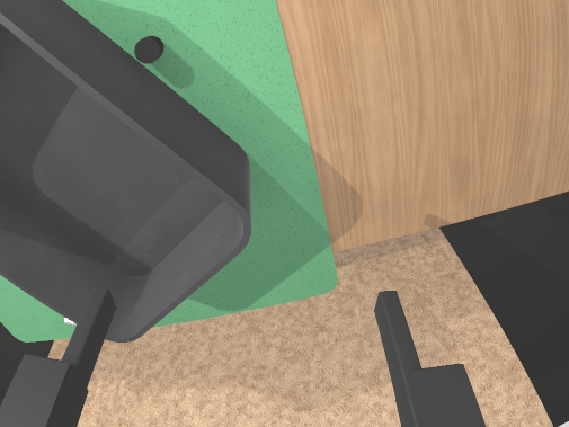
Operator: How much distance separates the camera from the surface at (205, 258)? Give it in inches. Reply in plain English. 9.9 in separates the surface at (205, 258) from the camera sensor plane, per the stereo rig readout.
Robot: Depth: 9.9 in.
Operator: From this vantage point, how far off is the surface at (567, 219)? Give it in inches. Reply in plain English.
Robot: The depth is 49.4 in.
